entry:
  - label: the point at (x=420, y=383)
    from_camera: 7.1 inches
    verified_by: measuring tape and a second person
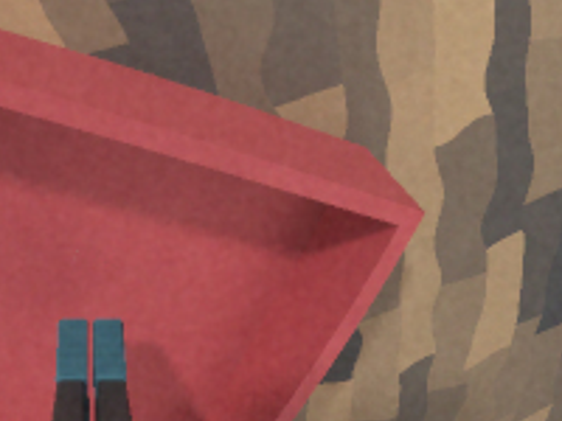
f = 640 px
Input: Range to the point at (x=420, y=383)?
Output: 7.1 inches
